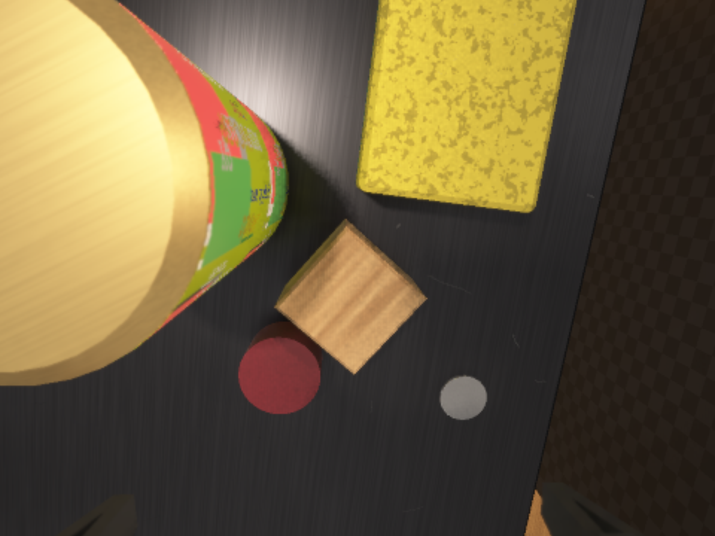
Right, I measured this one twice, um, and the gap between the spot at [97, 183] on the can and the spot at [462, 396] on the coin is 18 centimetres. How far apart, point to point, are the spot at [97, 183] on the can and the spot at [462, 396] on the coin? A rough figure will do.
It comes to 18 centimetres.
